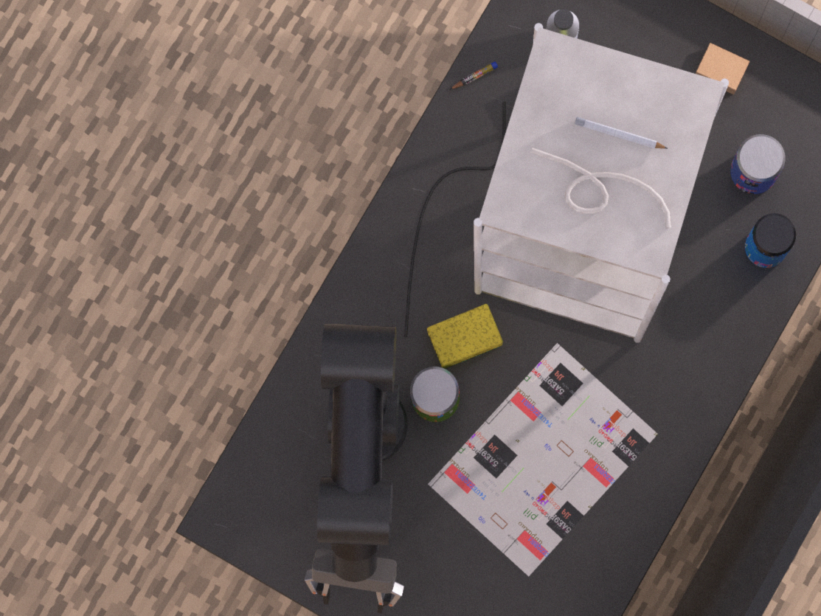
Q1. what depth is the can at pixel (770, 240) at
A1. 3.9 m

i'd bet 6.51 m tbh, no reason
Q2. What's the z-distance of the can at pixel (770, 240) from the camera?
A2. 3.9 m

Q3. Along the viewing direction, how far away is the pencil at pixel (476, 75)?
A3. 4.05 m

